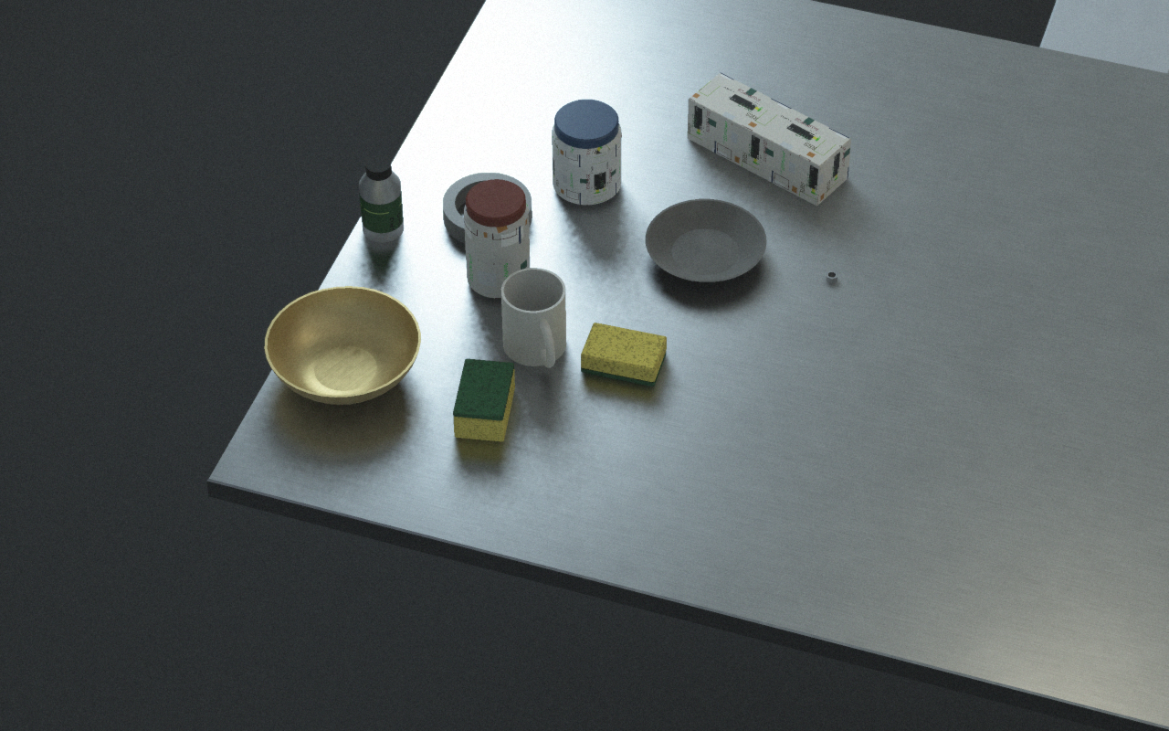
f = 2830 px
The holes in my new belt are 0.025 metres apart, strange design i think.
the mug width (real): 0.07 metres.
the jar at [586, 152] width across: 0.08 metres.
